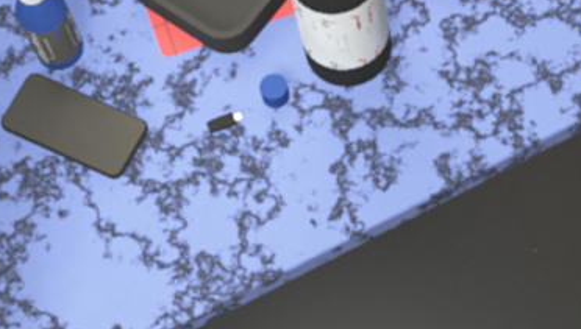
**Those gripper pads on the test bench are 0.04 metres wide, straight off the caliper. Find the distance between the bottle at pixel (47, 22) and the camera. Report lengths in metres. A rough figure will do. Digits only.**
2.1

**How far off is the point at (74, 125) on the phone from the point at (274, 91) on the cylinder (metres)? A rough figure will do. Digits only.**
0.2

